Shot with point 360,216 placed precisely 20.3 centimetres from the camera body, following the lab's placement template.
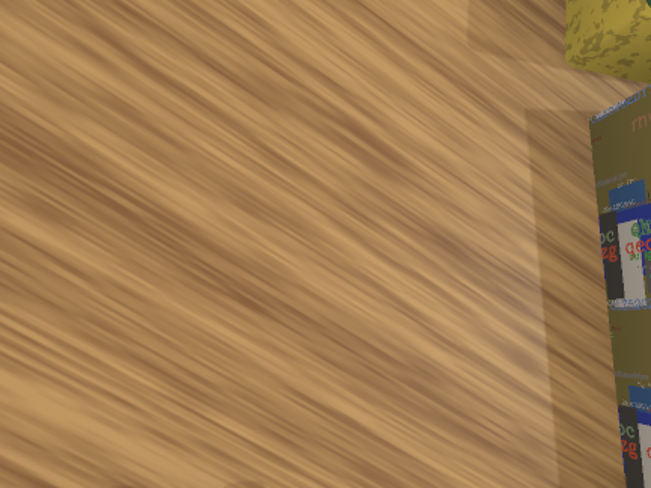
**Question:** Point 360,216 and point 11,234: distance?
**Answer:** 11.4 centimetres

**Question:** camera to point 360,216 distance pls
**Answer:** 20.3 centimetres

